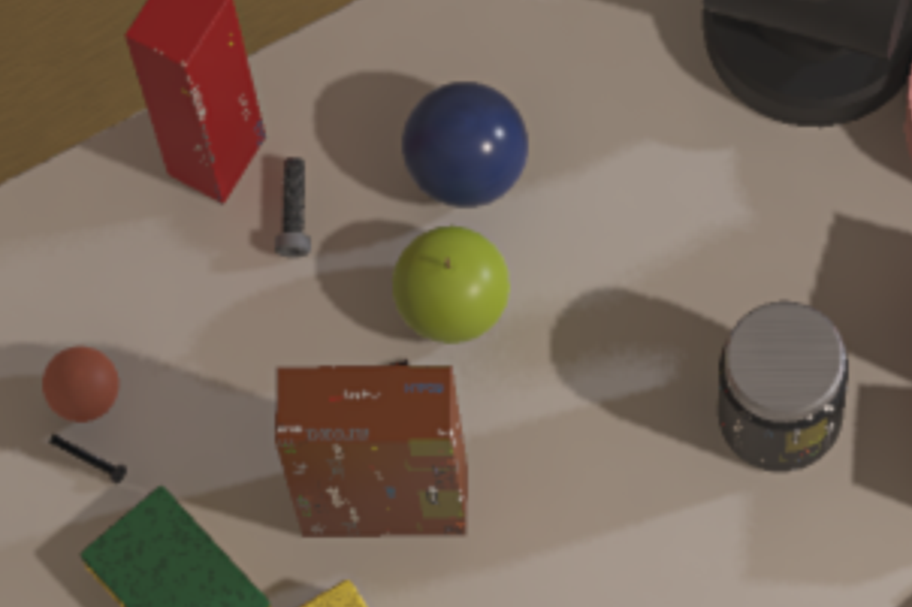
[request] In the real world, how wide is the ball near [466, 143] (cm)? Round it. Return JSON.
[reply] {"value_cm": 6}
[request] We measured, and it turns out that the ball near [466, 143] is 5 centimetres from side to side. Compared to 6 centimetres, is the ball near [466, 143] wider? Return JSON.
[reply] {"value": false}
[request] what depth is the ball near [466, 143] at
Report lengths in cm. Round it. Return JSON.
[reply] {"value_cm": 180}
